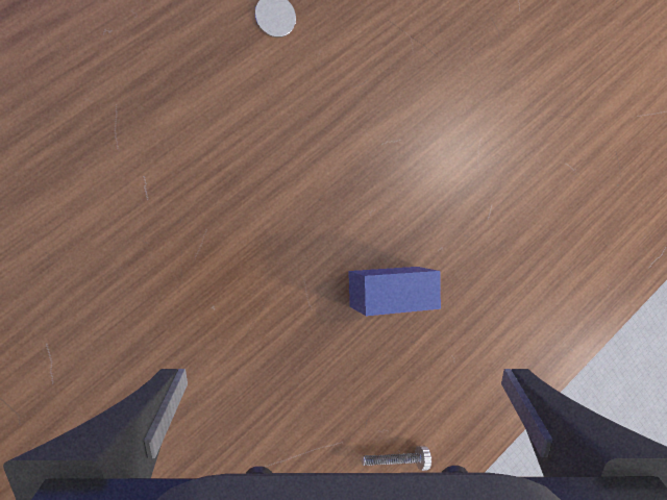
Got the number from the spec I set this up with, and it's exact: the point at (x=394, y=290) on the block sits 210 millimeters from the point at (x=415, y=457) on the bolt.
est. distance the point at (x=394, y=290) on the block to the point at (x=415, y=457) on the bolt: 210 millimeters.
